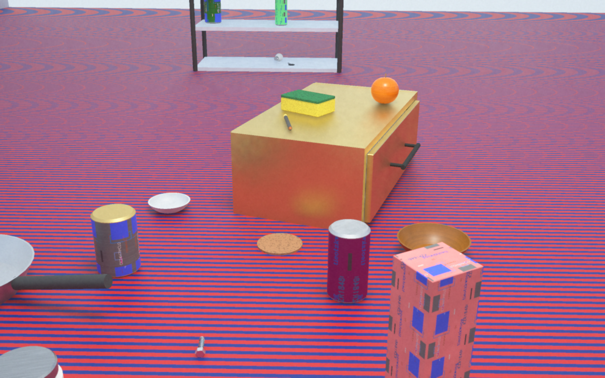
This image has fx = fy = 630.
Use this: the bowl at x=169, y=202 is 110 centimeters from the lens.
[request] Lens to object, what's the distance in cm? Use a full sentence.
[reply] The z-distance from the camera to the bowl at x=169, y=202 is 110 centimeters.
